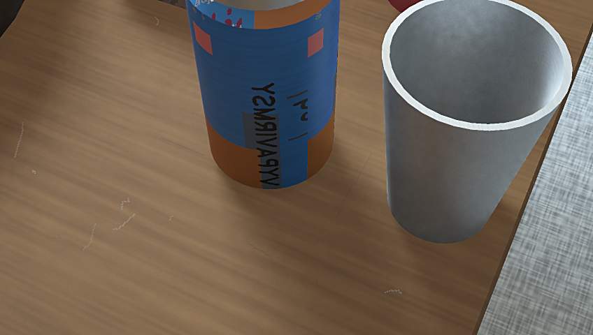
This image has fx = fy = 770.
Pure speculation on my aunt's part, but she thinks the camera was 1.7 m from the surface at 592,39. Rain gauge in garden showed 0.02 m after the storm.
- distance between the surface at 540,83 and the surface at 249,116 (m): 0.12
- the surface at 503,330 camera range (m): 1.01
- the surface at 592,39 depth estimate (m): 1.31
